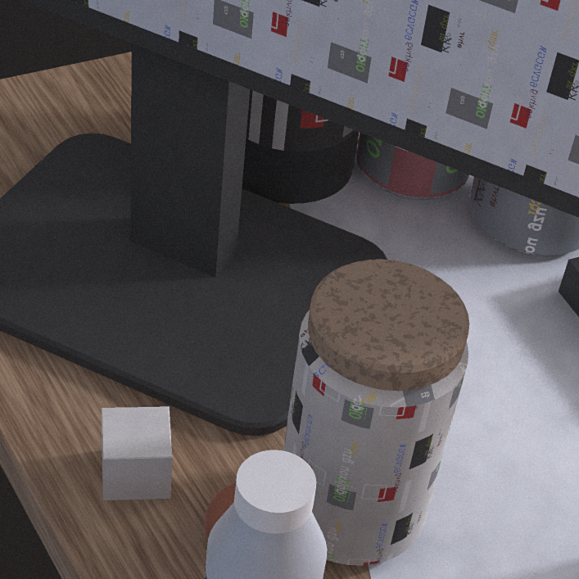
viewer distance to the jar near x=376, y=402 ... 57.1 cm
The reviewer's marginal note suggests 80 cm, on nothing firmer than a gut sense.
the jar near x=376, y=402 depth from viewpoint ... 57.1 cm
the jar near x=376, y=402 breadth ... 7.2 cm
